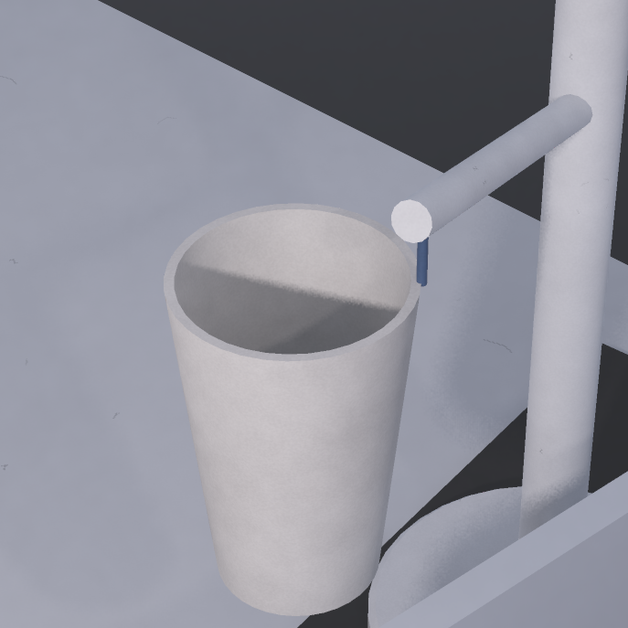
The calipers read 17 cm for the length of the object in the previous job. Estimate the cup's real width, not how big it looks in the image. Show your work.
Distance from the camera ~ 63.6 cm
Edge pixels: (191, 428), (405, 387)
Apparent size = sqrt((405 - 191)**2 + (428 - 387)**2) = 218 px
Focal length ~ 2190 px
Physical size = distance from the camera * apparent size / focal length = 63.6 * 218 / 2190 = 6.3 cm
